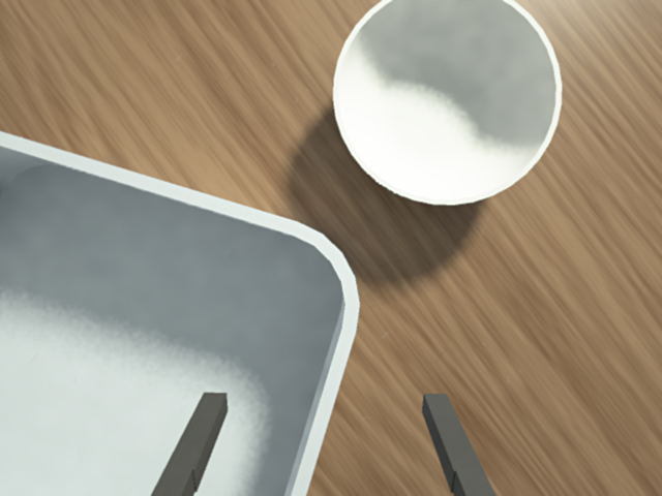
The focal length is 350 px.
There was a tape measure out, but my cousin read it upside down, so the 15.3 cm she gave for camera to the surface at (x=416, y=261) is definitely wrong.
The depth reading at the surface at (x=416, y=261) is 24 cm.
